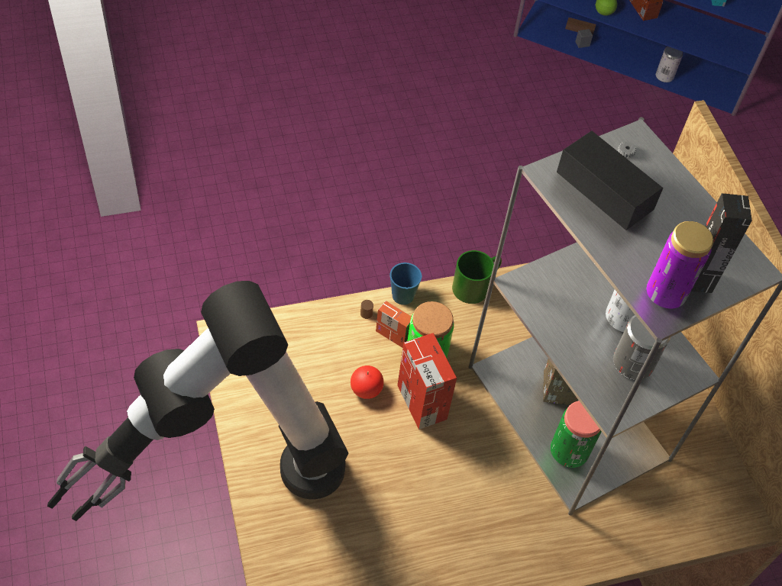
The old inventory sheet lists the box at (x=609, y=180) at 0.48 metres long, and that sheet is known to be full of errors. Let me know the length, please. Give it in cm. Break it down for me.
Depth: about 169.0 cm
Edges: (567, 147), (648, 212)
Size in the image = sqrt((648 - 567)^2 + (212 - 147)^2) = 104 px
Focal length: about 1090 px
Physical size = depth * size in the image / focal length = 169.0 * 104 / 1090 = 16.1 cm
